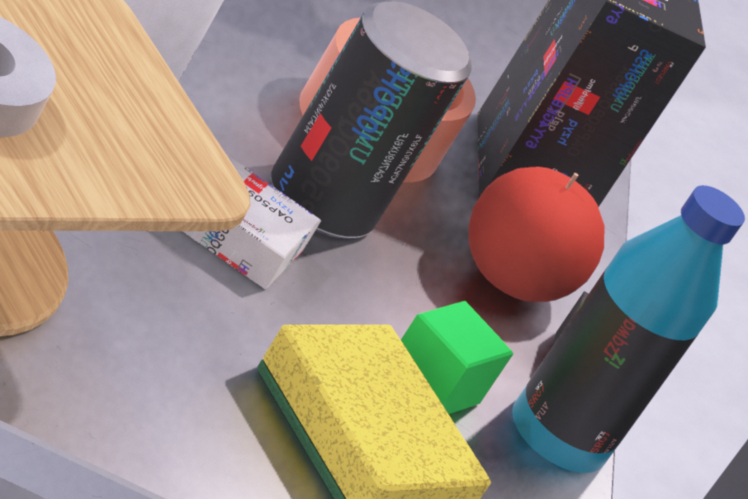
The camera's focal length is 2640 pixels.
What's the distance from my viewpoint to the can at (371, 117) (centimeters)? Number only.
141
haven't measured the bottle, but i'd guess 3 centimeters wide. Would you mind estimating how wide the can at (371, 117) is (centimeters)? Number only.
6
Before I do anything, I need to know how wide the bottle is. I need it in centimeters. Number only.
6
